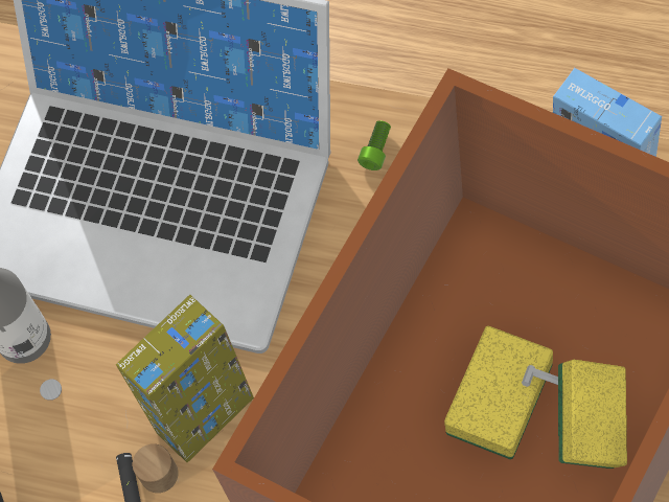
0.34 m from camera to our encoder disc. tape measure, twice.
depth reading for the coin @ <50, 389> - 1.68 m.
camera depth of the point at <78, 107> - 1.79 m.
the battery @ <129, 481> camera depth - 1.62 m.
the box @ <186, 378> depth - 1.5 m.
